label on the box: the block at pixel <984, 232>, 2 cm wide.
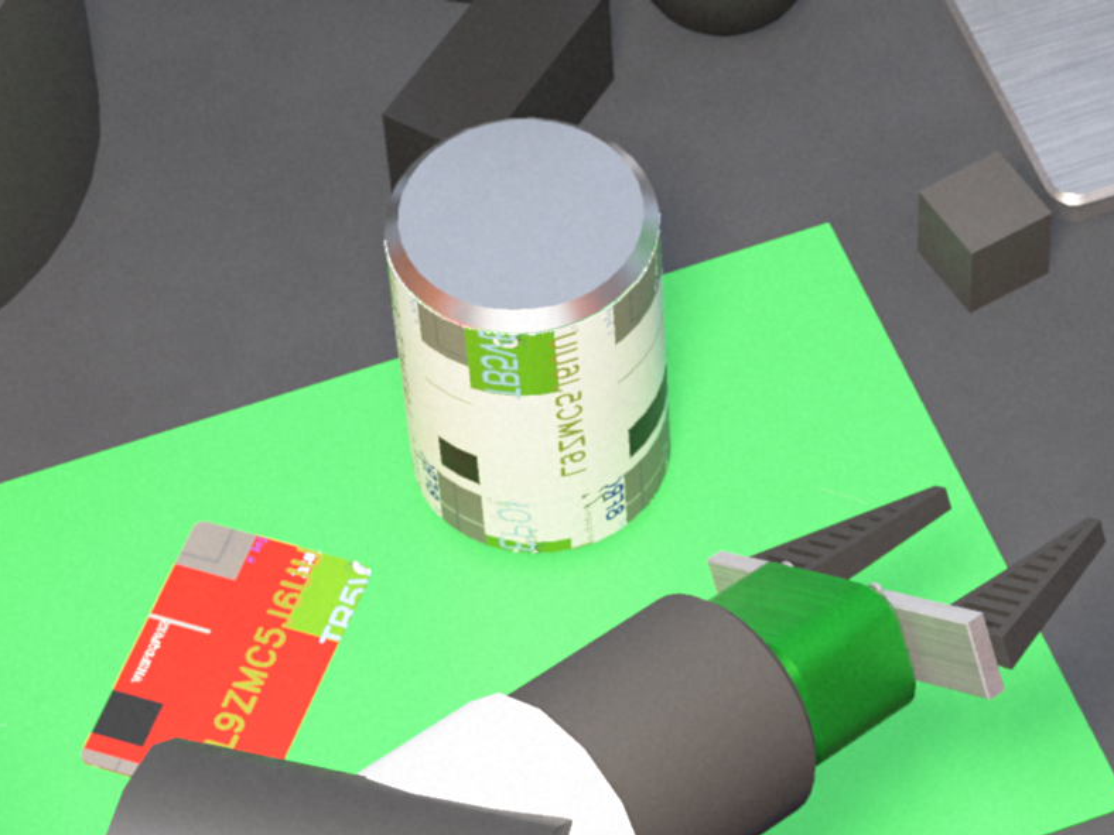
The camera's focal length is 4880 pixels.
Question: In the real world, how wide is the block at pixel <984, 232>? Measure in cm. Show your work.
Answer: Physical size: about 2.0 cm (as stated)
There's nothing to calculate: the width is 2.0 cm.
